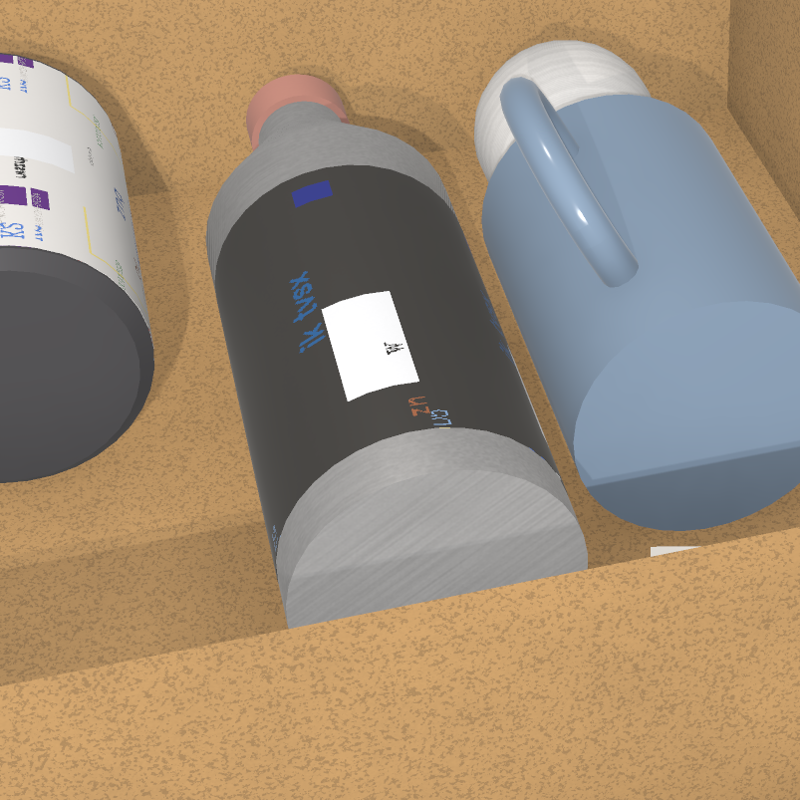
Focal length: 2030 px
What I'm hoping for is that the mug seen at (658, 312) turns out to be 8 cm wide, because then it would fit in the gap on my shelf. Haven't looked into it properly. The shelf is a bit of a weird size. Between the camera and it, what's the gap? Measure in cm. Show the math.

True size ≈ 6.9 cm
Opposite edges: (524, 340), (772, 238)
Apparent size = √((772 - 524)² + (340 - 238)²) = 268 px
Distance = focal length · true size / apparent size = 2030 · 6.9 / 268 = 52.3 cm
